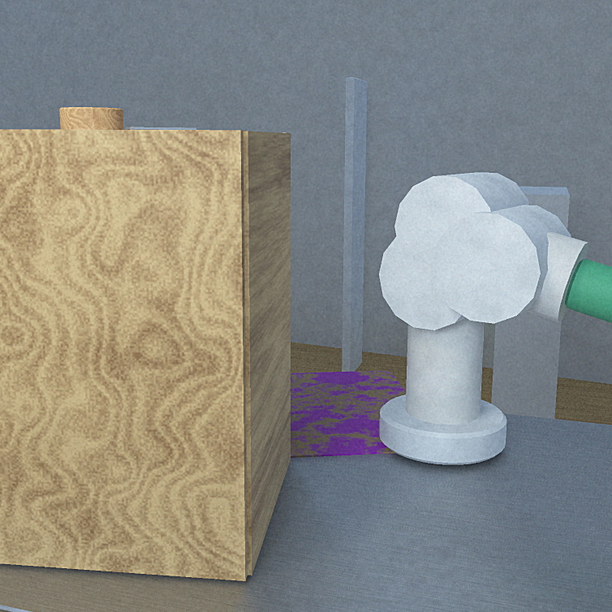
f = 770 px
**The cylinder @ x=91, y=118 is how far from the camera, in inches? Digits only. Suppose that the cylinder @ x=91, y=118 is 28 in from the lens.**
28

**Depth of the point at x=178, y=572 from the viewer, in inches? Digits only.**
26.1

